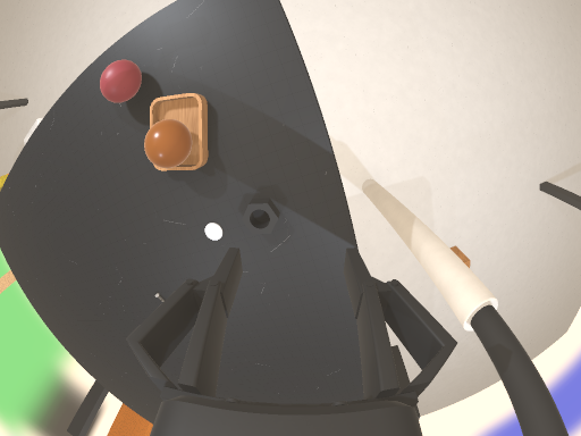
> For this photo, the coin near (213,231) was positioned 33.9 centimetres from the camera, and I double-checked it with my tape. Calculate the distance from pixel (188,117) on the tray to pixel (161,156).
7.4 centimetres
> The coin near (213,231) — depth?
33.9 centimetres
